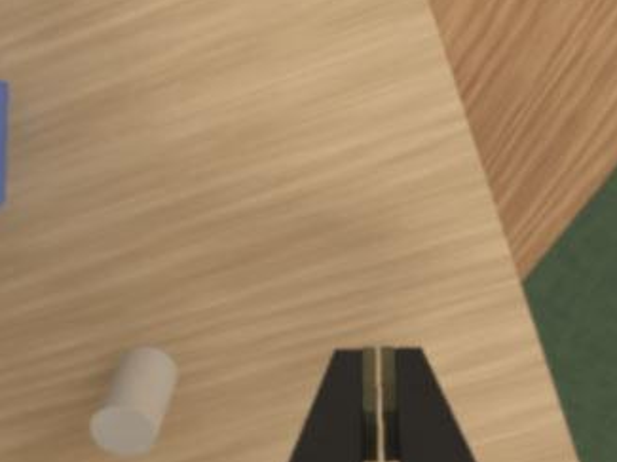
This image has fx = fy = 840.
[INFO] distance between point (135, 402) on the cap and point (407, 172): 9.7 cm
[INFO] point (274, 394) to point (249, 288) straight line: 3.9 cm
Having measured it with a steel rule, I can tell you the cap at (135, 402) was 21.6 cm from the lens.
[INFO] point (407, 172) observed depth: 20.3 cm
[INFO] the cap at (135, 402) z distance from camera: 21.6 cm
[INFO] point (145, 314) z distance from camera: 23.1 cm
